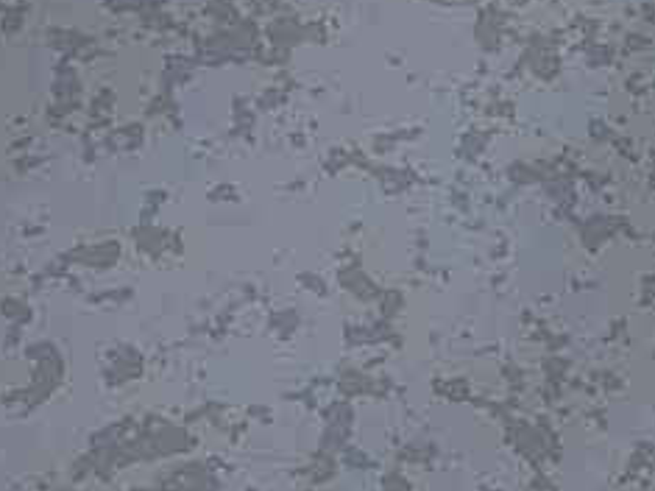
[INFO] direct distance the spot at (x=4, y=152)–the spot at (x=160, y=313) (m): 0.05
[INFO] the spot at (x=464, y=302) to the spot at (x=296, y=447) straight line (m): 0.05
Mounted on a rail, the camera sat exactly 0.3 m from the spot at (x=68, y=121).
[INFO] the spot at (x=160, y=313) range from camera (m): 0.29
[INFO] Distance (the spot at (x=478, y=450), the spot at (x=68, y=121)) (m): 0.11
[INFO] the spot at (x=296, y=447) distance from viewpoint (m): 0.28
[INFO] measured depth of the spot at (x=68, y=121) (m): 0.3
